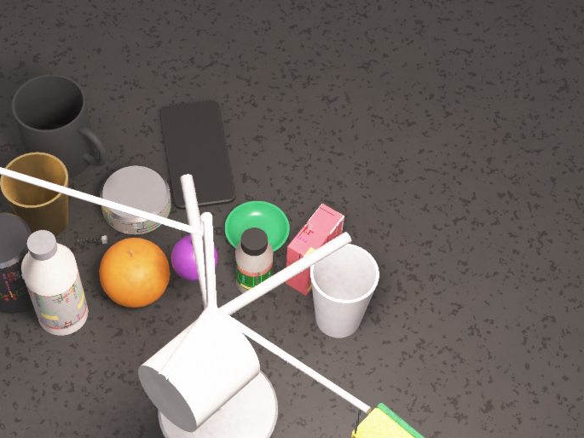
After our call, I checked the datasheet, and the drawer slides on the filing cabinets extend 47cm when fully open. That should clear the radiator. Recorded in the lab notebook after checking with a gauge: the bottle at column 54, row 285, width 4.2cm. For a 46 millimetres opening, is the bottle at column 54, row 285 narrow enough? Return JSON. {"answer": true}
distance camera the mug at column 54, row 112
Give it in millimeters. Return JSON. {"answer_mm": 1035}
